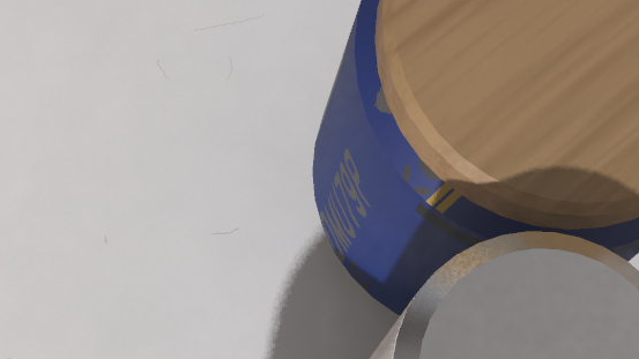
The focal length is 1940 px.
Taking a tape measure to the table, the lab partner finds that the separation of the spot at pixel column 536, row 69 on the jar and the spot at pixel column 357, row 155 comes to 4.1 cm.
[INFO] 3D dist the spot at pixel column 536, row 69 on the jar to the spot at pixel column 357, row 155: 4.1 cm
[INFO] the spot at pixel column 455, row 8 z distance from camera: 28.7 cm
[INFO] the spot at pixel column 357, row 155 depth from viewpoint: 31.5 cm
